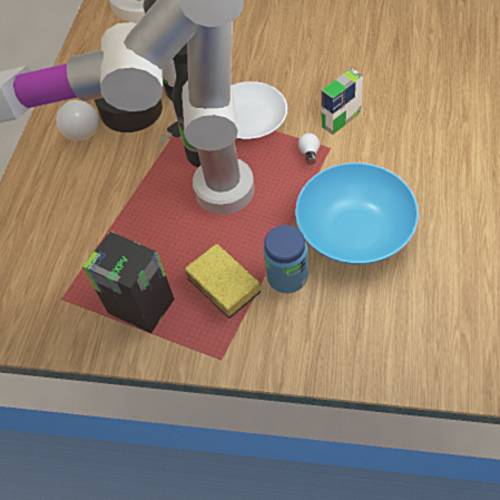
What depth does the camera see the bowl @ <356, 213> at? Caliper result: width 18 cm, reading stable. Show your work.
Real size ~ 18.0 cm (your figure)
Endpoints: (296, 213), (418, 213)
Size in the image = 418 - 296 = 122 px
Focal length ~ 720 px
Depth = focal length * real size / size in the image = 720 * 18.0 / 122 = 106.2 cm
